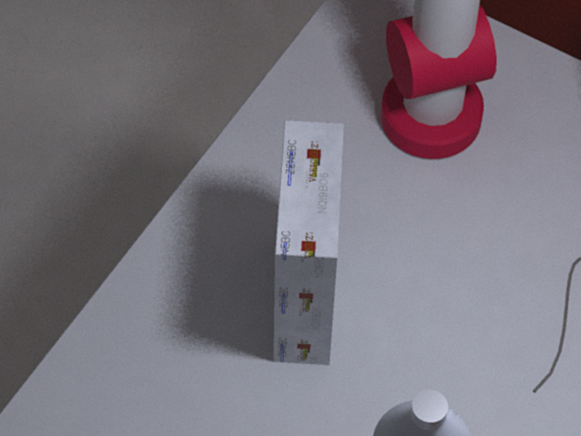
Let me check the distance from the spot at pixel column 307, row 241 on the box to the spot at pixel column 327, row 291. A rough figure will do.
Roughly 7 centimeters.
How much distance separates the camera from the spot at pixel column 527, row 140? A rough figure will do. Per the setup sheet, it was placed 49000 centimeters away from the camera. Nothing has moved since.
About 198 centimeters, going by the photo. Is 49000 centimeters a typo?
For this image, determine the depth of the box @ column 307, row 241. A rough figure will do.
Roughly 164 centimeters.
